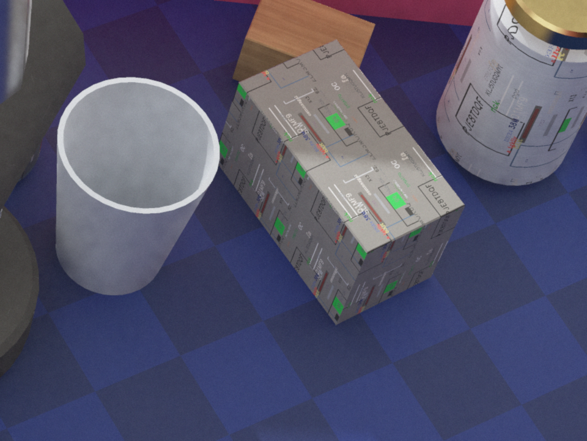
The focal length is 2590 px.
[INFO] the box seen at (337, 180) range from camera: 5 ft.
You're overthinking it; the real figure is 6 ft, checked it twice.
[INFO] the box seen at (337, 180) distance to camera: 6 ft.
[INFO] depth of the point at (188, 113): 6 ft.
